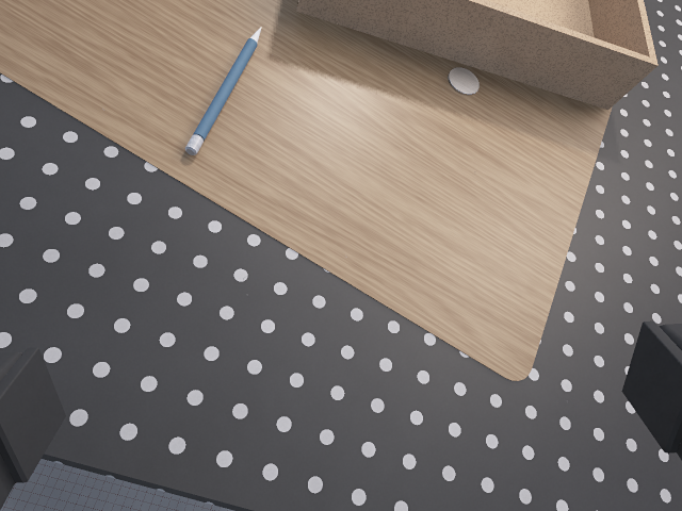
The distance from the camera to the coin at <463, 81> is 0.381m.
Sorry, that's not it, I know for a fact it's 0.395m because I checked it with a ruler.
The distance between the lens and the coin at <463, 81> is 0.395m.
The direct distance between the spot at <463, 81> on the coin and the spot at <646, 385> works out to 0.342m.
